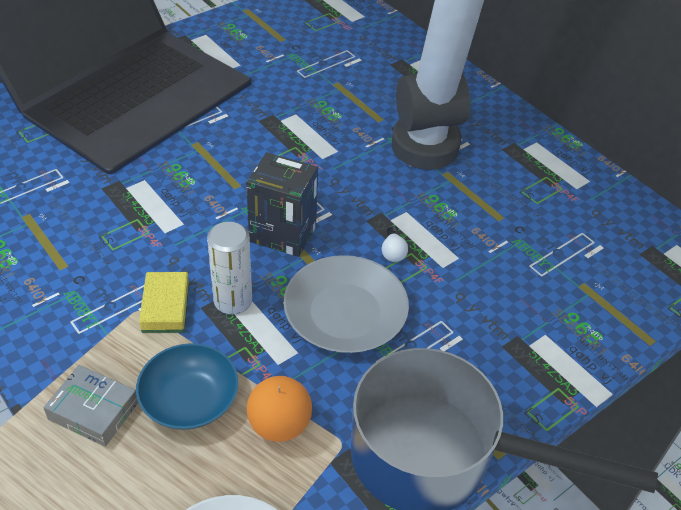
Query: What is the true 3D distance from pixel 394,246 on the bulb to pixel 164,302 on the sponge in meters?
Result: Straight line: 0.33 meters.
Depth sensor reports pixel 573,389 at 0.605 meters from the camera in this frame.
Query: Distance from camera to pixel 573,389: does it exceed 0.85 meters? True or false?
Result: false
